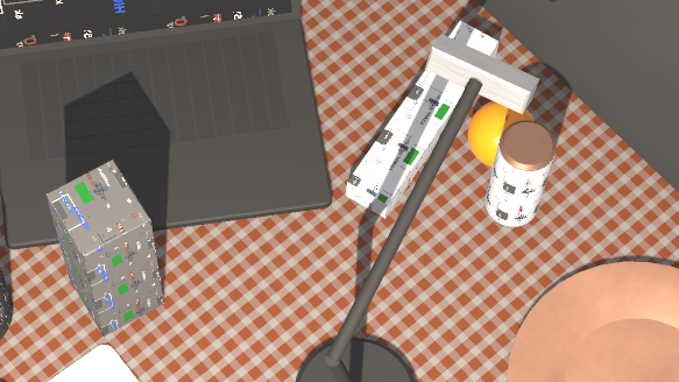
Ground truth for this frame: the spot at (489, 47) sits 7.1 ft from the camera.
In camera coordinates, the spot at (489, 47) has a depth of 7.1 ft.
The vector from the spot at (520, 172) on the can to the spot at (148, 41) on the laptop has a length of 1.7 ft.
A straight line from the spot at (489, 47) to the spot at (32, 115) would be 1.9 ft long.
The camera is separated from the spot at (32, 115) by 7 ft.
